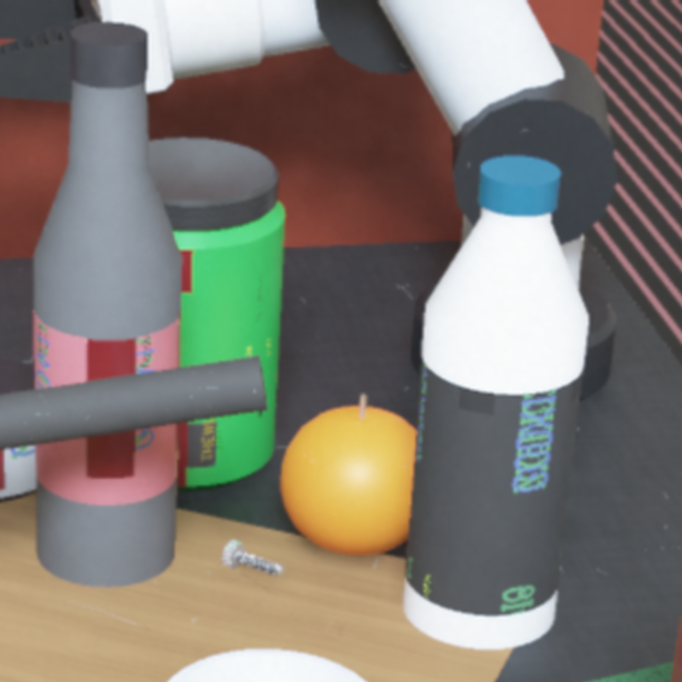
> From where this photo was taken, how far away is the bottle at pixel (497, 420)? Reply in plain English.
Around 93.8 cm.
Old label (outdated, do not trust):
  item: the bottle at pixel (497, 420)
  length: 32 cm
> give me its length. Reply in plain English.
Estimated 19.8 cm.
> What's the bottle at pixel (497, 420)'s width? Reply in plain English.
roughly 6 cm
